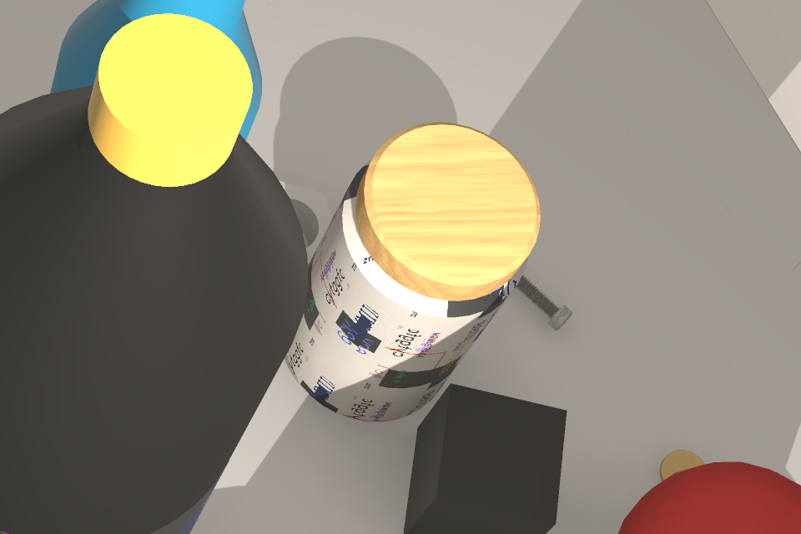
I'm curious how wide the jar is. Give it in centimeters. 6 centimetres
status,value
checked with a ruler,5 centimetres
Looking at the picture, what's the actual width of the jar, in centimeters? 5 centimetres
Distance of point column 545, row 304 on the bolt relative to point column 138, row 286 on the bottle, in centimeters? 29 centimetres
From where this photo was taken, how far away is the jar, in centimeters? 52 centimetres
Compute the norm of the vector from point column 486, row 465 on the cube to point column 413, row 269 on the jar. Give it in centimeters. 8 centimetres
